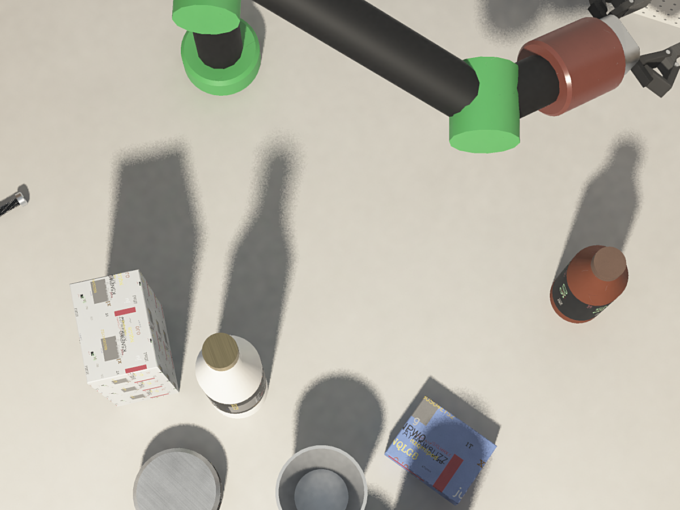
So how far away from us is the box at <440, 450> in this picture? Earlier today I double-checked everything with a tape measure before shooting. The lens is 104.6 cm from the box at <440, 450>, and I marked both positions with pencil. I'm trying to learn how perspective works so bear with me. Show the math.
Distance ≈ 104.6 cm, as given
There's nothing to calculate: the depth is 104.6 cm.
